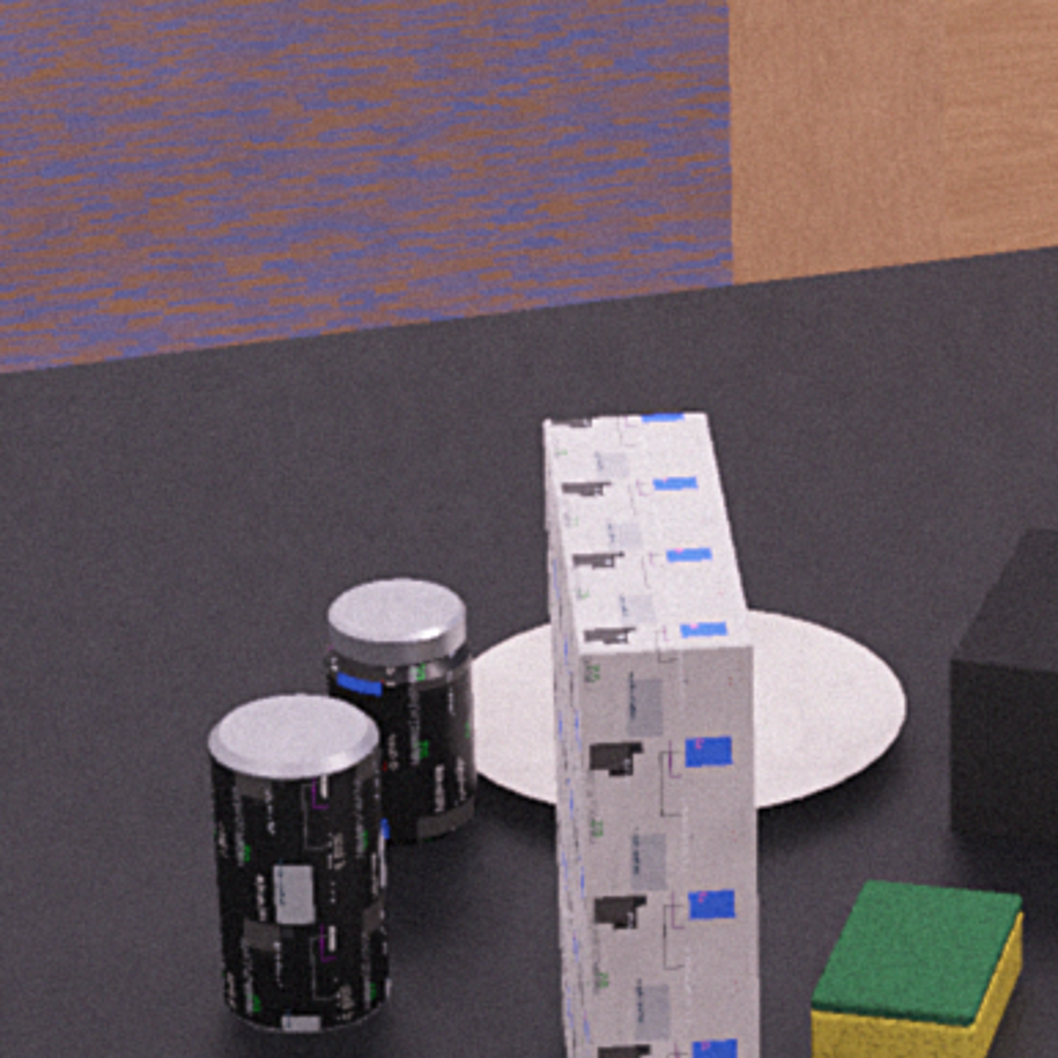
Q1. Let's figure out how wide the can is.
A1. 6 centimeters

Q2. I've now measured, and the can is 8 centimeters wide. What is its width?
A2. 8 centimeters

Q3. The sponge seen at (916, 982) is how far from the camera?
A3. 294 centimeters

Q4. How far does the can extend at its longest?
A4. 17 centimeters

